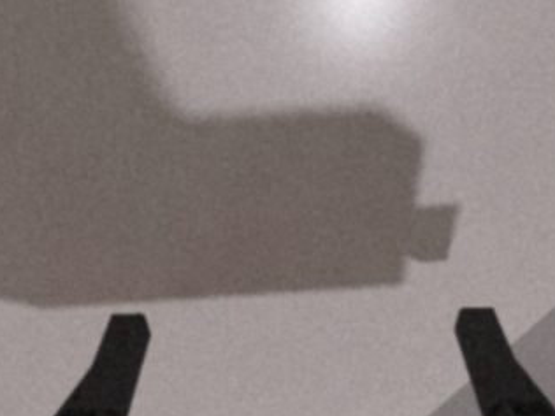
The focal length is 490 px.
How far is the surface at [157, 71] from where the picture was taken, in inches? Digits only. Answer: 5.1
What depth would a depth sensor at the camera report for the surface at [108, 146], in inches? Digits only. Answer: 5.6
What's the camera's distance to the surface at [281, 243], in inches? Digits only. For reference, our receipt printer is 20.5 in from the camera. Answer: 6.5
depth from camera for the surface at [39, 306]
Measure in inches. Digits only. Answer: 7
